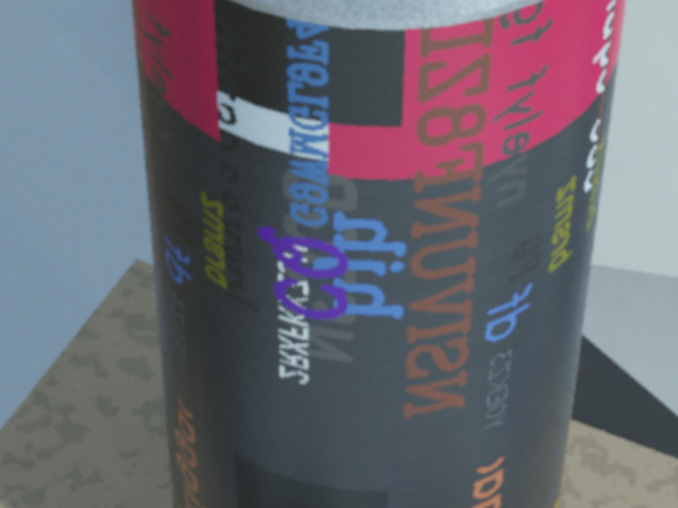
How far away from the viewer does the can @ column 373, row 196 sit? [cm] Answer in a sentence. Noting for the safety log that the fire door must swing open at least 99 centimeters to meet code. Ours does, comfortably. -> That's 19.3 centimeters.
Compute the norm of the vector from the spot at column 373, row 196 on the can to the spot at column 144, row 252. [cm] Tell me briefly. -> Close to 38.3 centimeters.
